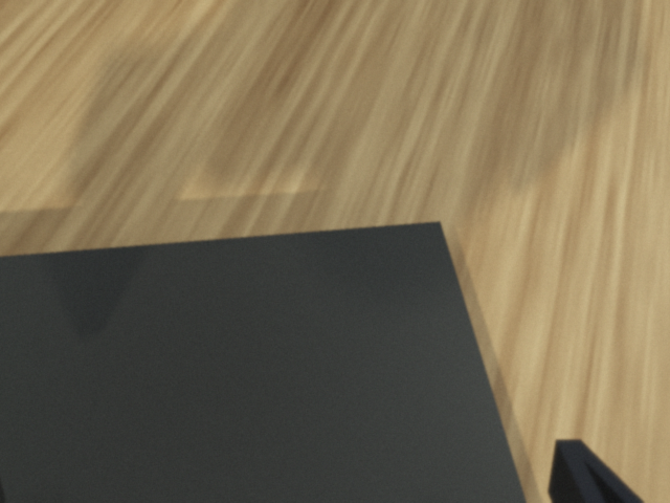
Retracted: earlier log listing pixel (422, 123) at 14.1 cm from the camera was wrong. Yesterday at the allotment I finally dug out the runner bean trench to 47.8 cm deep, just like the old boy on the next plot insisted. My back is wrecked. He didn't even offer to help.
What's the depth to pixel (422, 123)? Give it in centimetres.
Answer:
18.6 cm.
